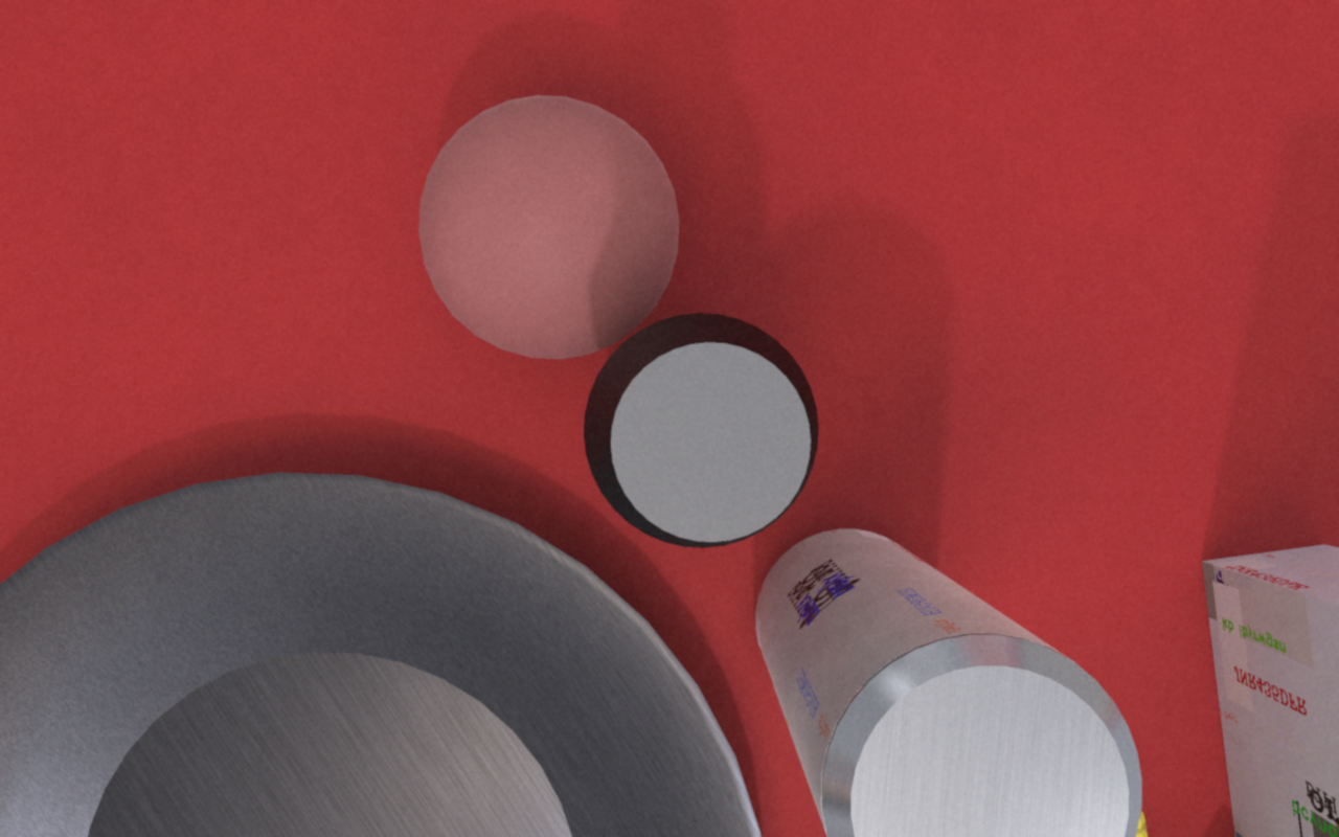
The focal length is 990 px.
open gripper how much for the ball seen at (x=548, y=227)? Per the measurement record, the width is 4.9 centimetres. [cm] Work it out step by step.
Real size ~ 4.9 cm (from the question)
Answer: 4.9 cm
